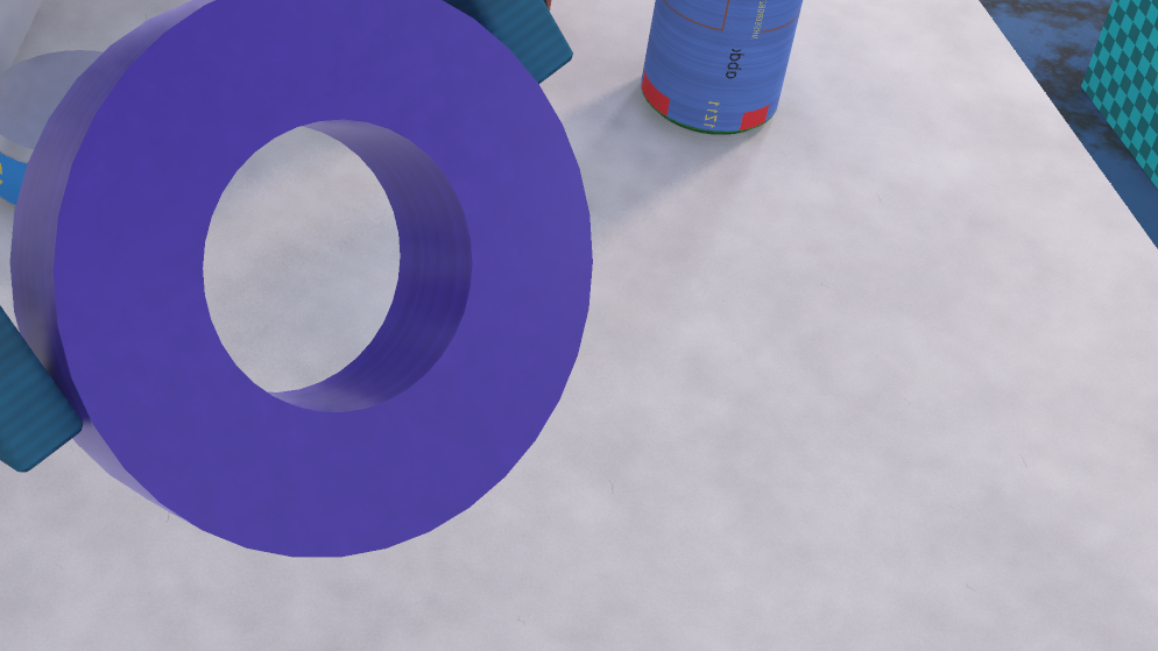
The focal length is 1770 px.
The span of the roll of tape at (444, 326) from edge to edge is 6.4 cm.
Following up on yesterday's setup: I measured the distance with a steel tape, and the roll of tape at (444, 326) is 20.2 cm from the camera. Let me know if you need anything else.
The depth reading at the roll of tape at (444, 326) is 20.2 cm.
